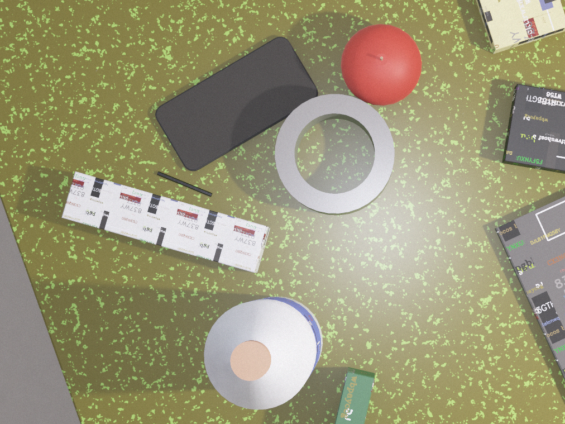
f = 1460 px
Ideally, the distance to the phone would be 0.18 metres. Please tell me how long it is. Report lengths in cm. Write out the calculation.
Distance ≈ 141.6 cm
Endpoints: (170, 143), (303, 64)
Apparent span = √((303 - 170)² + (143 - 64)²) = 155 px
Actual span = distance · apparent span / focal length = 141.6 · 155 / 1460 = 15.0 cm
